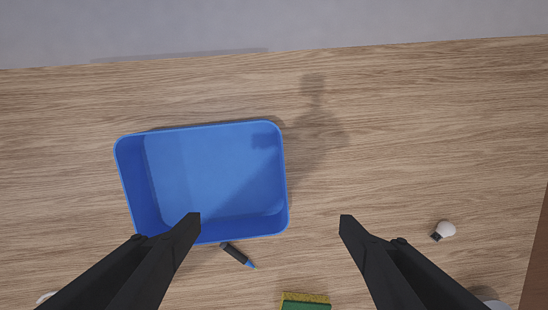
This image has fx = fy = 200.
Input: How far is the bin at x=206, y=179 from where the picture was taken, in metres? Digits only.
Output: 0.365
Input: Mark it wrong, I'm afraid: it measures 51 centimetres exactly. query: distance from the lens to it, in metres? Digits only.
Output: 0.51
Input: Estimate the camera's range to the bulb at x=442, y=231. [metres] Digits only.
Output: 0.563
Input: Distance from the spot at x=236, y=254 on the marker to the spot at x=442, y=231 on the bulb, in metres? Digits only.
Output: 0.569
